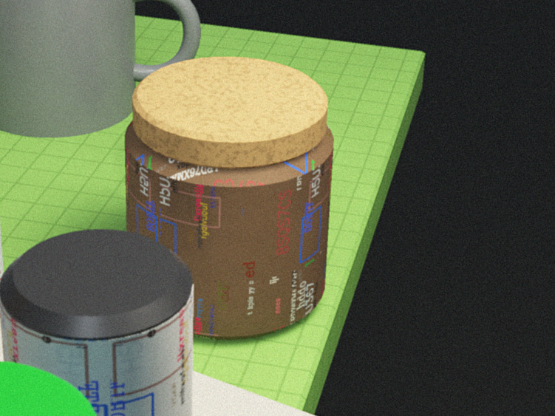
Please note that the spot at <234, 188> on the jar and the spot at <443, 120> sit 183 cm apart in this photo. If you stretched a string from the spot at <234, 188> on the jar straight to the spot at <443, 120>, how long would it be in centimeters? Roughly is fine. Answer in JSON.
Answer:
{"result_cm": 183}
